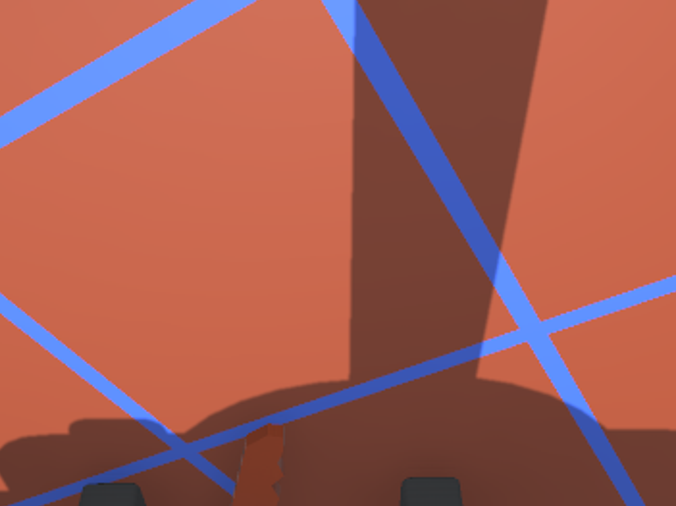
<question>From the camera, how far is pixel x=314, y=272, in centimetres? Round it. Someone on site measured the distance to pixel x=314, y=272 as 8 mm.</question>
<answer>That 8 mm doesn't fit this picture. I'd estimate 8 centimeters.</answer>
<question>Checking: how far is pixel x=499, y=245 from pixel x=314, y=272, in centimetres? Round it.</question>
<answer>2 centimeters</answer>
